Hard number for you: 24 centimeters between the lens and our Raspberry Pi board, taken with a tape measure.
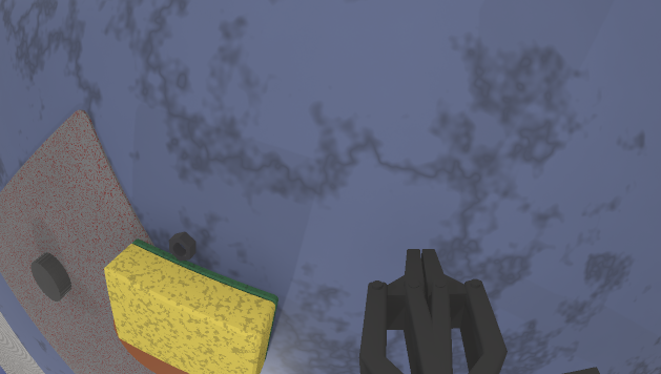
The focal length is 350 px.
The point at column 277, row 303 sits 22 centimeters from the camera.
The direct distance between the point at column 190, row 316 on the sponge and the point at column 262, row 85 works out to 13.4 centimeters.
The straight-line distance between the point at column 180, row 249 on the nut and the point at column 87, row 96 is 12 centimeters.
